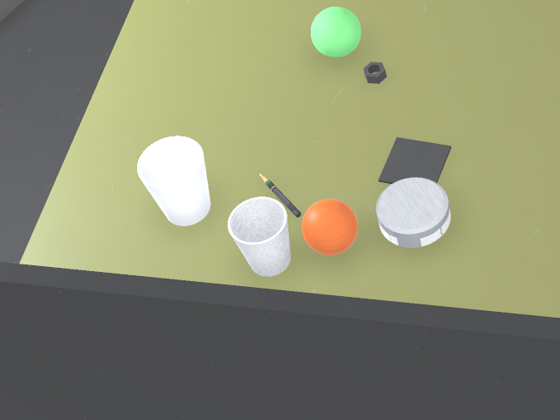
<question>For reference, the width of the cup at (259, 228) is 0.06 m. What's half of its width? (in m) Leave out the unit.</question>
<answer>0.03</answer>
